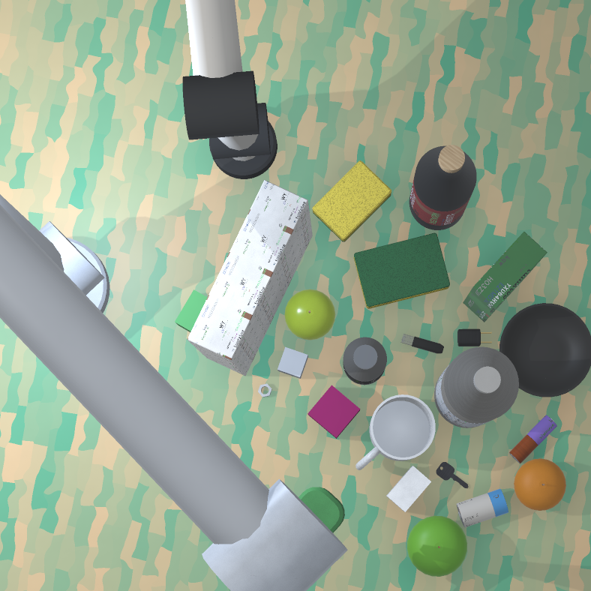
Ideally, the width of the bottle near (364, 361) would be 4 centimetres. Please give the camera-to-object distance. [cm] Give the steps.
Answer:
Actual span ≈ 5.5 cm
Edges: (343, 361), (386, 361)
Span in pixels = 386 − 343 = 43 px
Focal length ≈ 1640 px
Depth = focal length × actual span / span in pixels = 1640 × 5.5 / 43 = 209.8 cm
